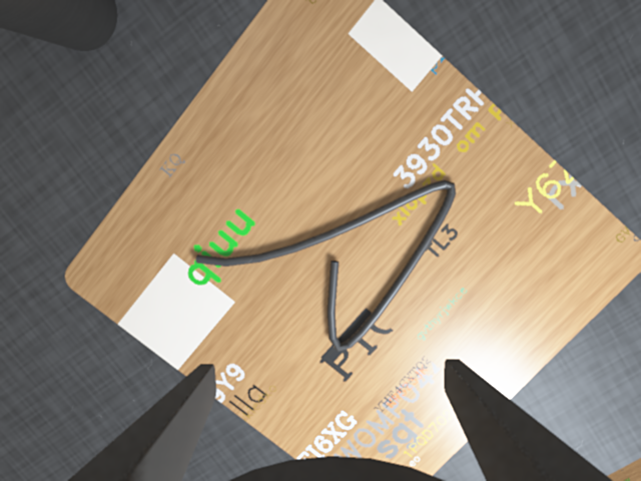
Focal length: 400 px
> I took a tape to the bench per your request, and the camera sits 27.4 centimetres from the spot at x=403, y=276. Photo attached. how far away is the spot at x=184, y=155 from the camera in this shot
Depth: 26.8 centimetres.
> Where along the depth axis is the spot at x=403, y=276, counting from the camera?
It's 27.4 centimetres.
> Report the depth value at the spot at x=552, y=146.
26.4 centimetres.
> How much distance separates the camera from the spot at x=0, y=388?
30 centimetres.
